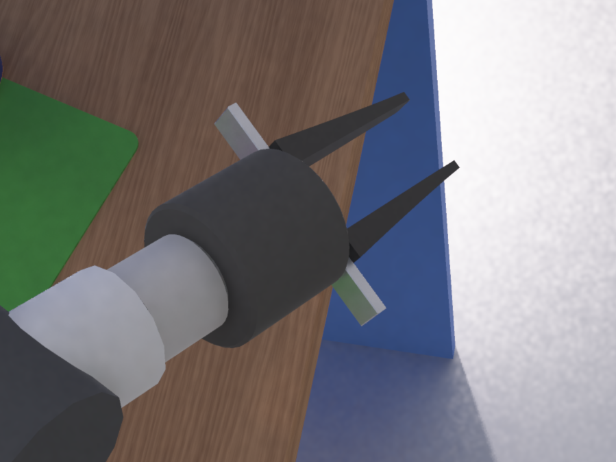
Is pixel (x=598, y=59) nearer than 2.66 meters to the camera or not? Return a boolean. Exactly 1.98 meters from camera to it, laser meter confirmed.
true
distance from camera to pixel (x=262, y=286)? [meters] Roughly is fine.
That's 0.57 meters.
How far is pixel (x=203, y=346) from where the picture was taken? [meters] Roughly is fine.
It's 0.84 meters away.
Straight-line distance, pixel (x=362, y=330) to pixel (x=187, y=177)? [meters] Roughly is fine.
0.91 meters
